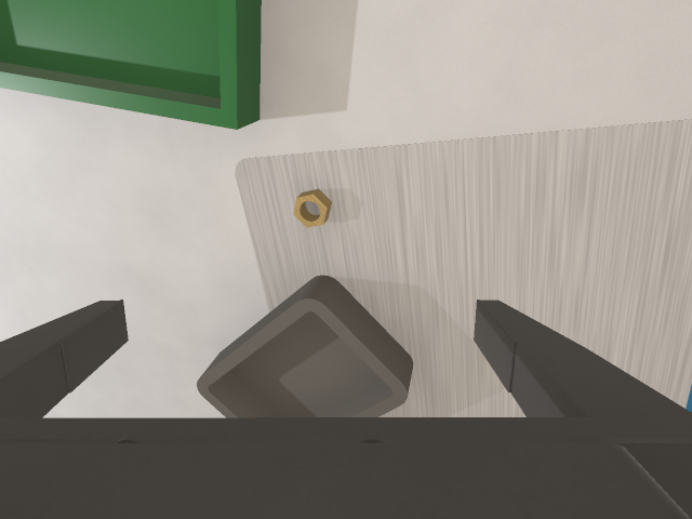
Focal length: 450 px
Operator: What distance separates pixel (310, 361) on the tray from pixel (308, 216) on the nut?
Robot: 95 mm
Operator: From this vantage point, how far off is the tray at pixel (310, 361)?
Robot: 273 mm
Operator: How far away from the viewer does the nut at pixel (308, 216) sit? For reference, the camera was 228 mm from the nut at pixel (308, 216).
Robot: 228 mm
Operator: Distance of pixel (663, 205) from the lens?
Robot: 188 mm
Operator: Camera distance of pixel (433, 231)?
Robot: 219 mm
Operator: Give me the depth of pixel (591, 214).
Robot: 197 mm
